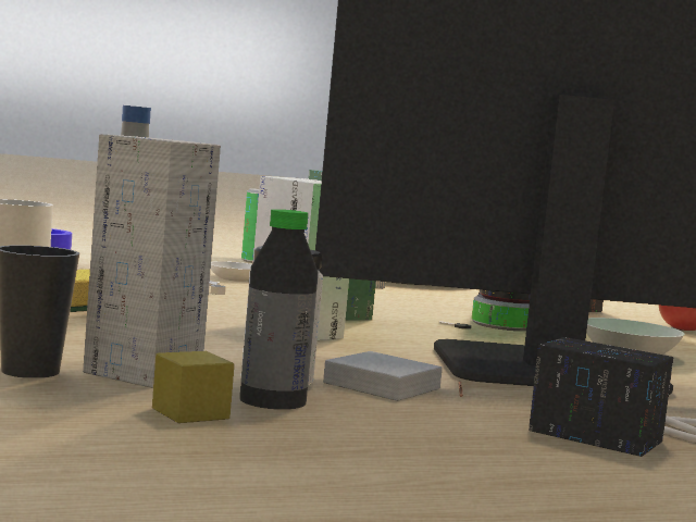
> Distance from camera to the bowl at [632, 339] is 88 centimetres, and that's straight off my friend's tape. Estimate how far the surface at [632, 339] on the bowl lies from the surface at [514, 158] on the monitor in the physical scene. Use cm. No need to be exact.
20
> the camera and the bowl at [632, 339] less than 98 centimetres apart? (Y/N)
Y
